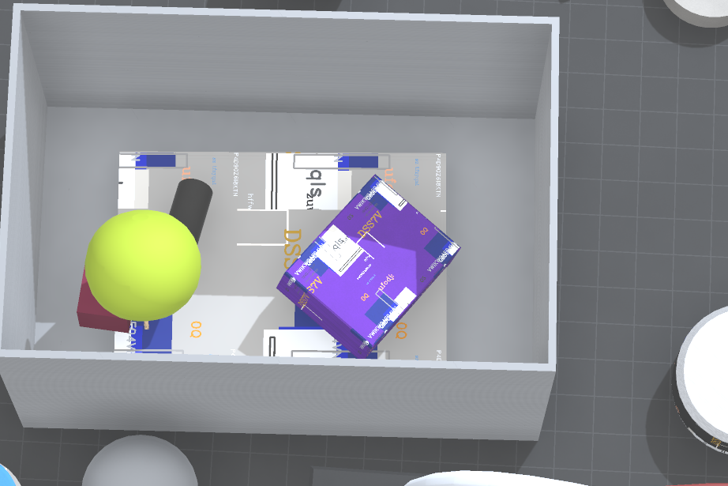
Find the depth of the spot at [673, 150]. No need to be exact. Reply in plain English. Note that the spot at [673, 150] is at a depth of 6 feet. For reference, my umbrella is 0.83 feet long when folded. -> No need to estimate: it's 6 feet.
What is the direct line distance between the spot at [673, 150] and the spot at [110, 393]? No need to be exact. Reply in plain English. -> 1 foot
